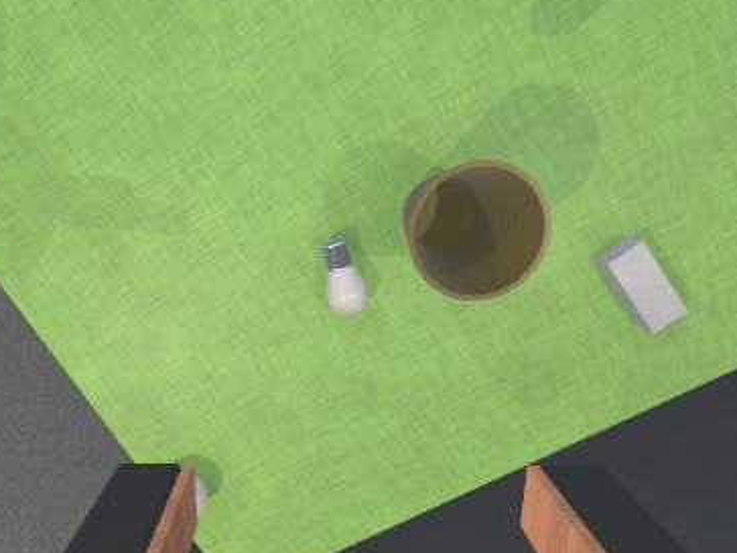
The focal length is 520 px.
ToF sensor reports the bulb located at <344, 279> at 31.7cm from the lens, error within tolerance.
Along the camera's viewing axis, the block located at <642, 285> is 34.4cm out.
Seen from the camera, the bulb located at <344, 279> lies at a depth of 31.7cm.
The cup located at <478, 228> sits 32.8cm from the camera.
